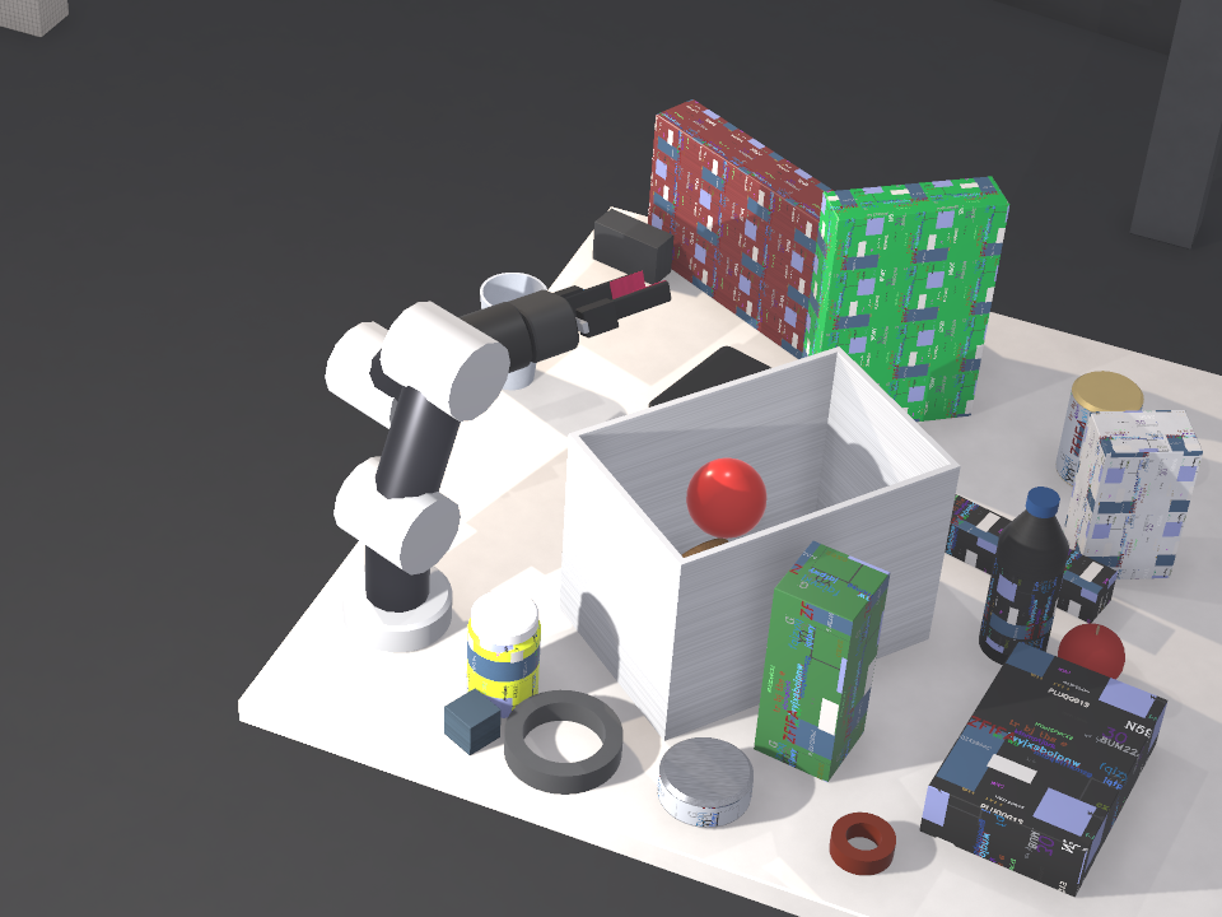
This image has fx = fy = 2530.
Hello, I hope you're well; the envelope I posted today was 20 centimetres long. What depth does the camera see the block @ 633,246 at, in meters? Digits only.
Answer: 2.86
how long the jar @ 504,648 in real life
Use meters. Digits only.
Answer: 0.12
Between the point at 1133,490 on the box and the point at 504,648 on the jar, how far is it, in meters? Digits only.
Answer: 0.65
